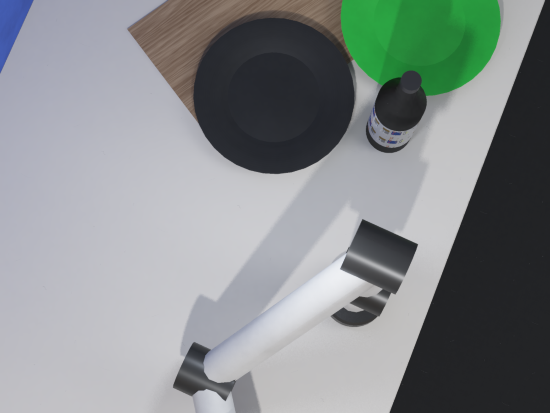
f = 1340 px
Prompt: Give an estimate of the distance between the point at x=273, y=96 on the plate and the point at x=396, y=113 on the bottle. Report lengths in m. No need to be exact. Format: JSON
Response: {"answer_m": 0.3}

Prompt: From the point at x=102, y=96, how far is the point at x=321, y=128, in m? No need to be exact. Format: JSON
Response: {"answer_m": 0.4}

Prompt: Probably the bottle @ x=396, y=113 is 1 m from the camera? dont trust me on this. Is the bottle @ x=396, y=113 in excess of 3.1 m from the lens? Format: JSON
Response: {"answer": false}

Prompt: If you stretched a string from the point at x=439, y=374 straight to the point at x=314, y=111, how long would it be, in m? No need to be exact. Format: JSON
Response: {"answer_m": 1}

